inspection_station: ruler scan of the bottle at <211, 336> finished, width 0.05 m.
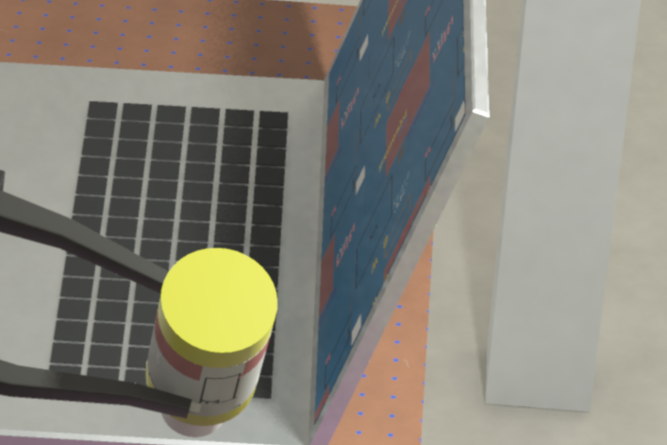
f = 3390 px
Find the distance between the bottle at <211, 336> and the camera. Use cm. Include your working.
Actual size = 5.0 cm, as given
Edges: (153, 329), (263, 357)
Size in the image = √((263 − 153)² + (357 − 329)²) = 114 px
Depth = focal length × actual size ÷ size in the image = 3390 × 5.0 ÷ 114 = 148.7 cm
